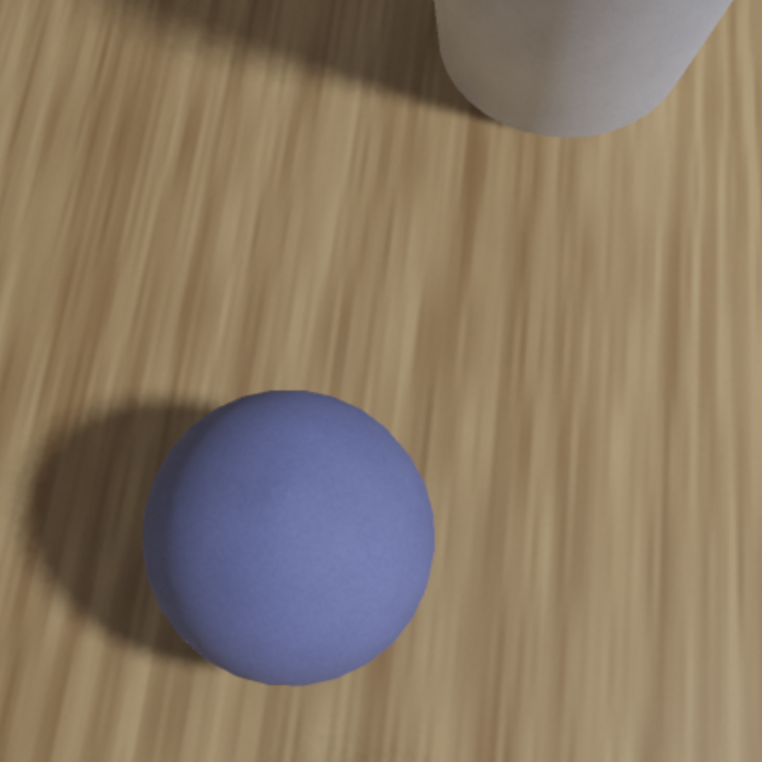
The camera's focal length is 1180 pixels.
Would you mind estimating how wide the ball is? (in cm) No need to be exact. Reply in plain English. The true width of the ball is 5 centimetres.
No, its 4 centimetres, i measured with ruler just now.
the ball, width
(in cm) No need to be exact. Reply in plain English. Edge to edge, the ball spans 4 centimetres.
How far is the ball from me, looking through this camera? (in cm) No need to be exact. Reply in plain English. The ball is at a depth of 15 centimetres.
